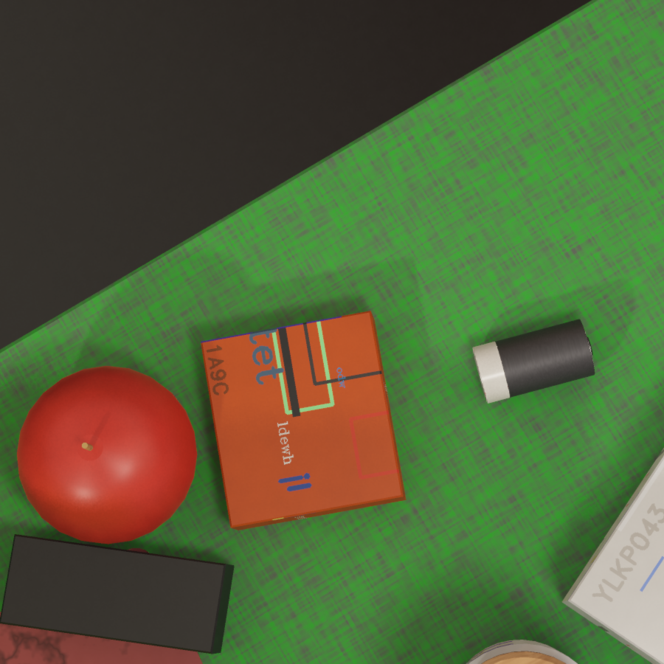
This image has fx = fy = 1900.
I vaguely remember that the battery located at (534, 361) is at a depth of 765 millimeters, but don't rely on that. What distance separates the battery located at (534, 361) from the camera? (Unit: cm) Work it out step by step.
Actual size ≈ 5.1 cm
Edge pixels: (478, 375), (590, 345)
Size in the image = √((590 - 478)² + (375 - 345)²) = 116 px
Depth = focal length × actual size / size in the image = 1900 × 5.1 / 116 = 83.5 cm
